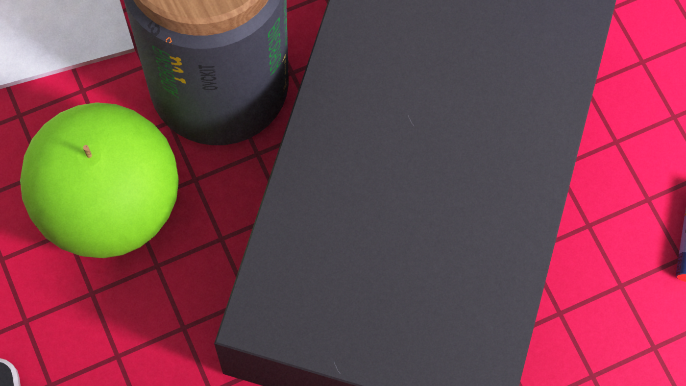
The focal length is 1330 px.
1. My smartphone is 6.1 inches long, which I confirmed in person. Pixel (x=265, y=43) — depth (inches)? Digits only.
23.6
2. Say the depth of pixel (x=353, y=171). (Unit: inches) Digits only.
24.2
